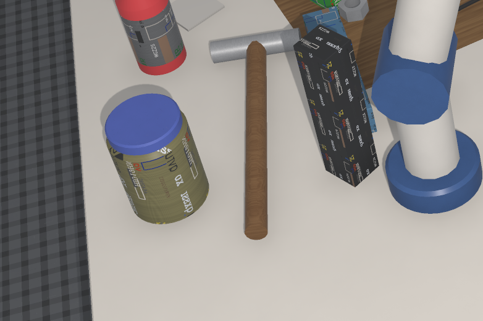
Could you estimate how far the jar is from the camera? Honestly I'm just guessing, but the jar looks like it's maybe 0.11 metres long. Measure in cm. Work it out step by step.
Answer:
True size ~ 14.4 cm
Endpoints: (132, 97), (182, 218)
Size in the image = sqrt((182 - 132)**2 + (218 - 97)**2) = 131 px
Focal length ~ 1410 px
Distance = focal length * true size / size in the image = 1410 * 14.4 / 131 = 155.0 cm
